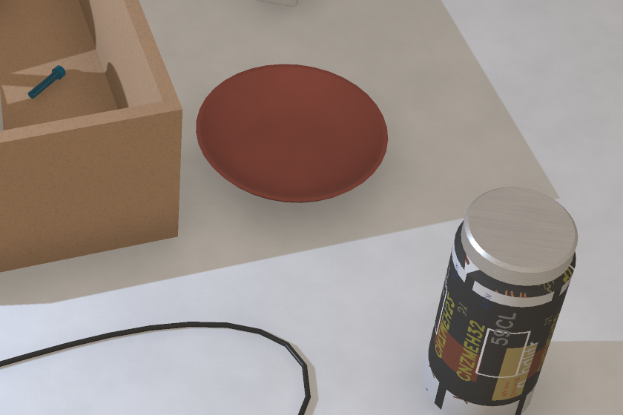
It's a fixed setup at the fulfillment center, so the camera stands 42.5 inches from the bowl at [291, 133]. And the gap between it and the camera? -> Using the given value, 42.5 inches.
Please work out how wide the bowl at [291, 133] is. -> 5.1 inches
